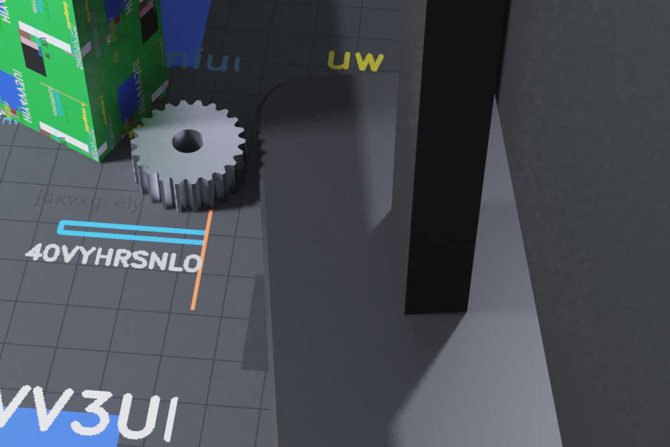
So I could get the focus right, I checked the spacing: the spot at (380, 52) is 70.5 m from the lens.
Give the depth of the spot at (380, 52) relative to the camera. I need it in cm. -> It looks closer to 70.5cm, so I'd double-check that 70.5 m.
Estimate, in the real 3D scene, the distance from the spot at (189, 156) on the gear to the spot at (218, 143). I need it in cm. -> 1.4cm
